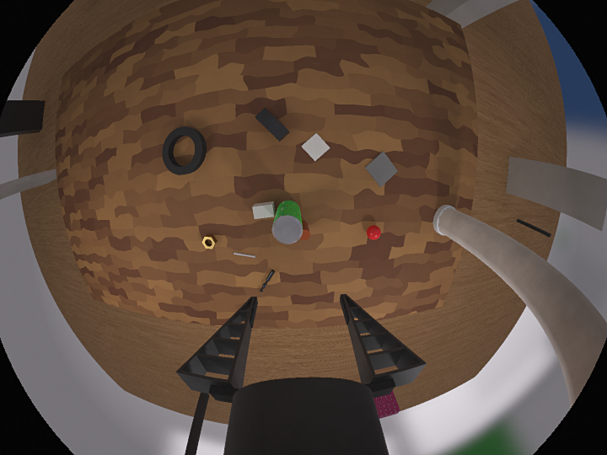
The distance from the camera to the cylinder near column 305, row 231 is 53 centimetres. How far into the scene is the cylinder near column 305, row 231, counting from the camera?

53 centimetres.

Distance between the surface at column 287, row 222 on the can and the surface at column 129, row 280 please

I get 83 centimetres.

